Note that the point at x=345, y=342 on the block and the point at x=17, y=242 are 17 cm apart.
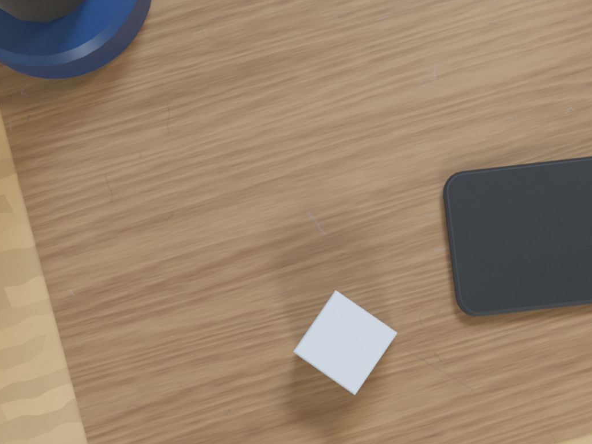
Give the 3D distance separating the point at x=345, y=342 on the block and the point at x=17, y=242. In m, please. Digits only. 0.17
